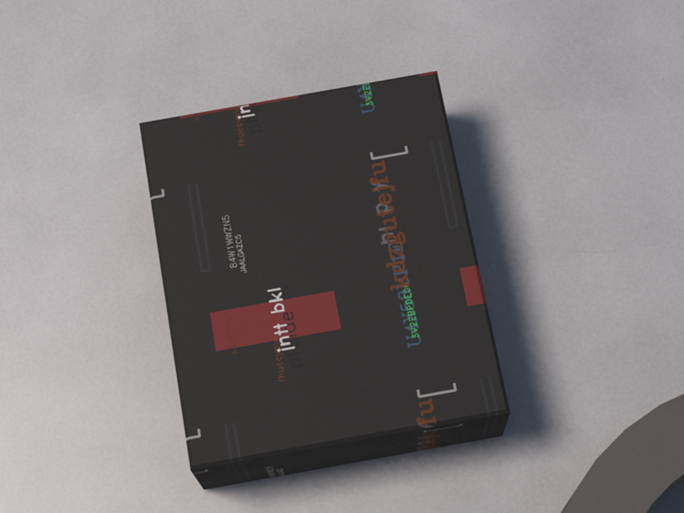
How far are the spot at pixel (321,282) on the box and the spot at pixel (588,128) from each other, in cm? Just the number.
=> 8.3
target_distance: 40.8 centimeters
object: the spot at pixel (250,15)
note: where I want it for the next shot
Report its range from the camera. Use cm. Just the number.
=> 39.7
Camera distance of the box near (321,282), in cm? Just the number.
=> 34.7
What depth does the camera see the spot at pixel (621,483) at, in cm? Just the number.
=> 33.4
